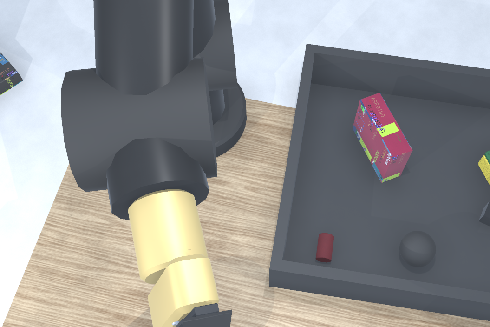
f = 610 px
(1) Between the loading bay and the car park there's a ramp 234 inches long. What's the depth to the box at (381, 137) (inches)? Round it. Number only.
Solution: 29
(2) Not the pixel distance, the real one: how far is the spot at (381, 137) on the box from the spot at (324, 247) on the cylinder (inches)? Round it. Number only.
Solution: 6
